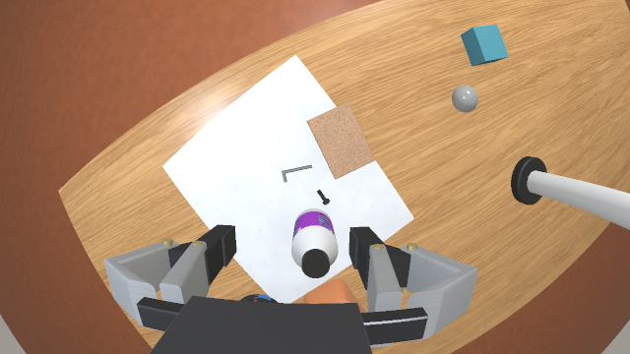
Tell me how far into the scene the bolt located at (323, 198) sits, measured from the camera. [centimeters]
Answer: 39 cm
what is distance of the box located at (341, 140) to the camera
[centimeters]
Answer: 36.4 cm
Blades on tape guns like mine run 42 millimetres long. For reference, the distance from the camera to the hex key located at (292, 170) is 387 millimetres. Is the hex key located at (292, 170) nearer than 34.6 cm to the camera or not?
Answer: No
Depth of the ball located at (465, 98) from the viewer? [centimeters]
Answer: 34.4 cm
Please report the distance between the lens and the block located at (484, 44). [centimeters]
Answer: 32.9 cm
